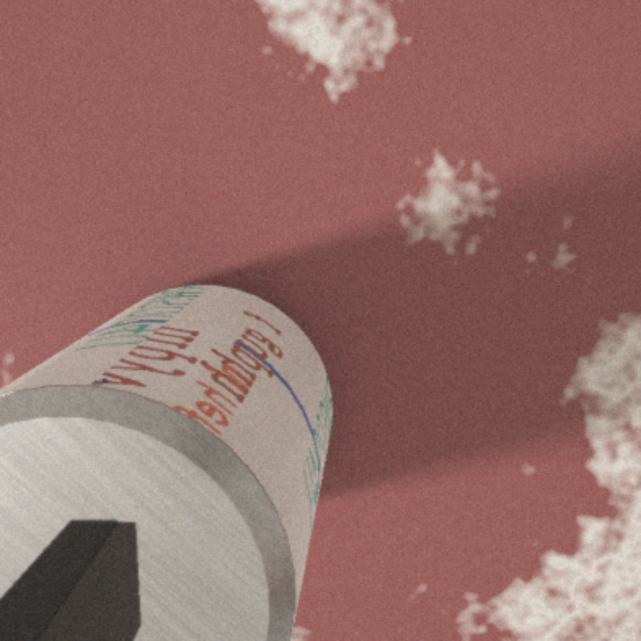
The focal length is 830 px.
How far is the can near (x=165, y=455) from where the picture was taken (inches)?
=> 5.4 inches
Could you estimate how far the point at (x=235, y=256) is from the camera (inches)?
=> 9.5 inches
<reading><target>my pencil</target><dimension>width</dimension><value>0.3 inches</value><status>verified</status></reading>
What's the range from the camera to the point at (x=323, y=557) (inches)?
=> 10.2 inches
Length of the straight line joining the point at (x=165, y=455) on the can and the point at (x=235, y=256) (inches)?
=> 4.4 inches
